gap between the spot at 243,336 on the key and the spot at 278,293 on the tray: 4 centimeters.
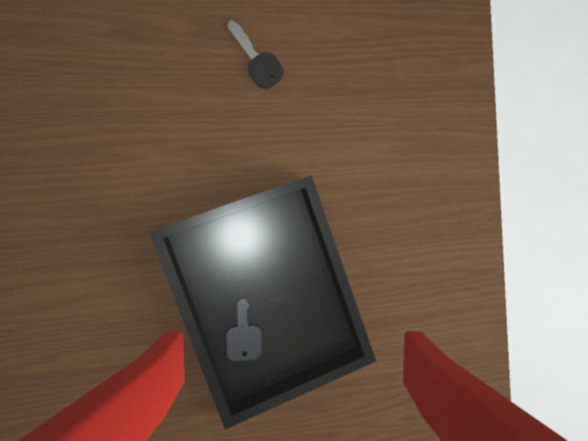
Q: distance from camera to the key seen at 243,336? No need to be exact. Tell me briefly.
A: Depth: 26 centimeters.
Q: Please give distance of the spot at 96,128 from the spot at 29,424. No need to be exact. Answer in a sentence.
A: It comes to 21 centimeters.
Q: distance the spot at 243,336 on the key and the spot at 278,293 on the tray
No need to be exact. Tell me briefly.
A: 4 centimeters
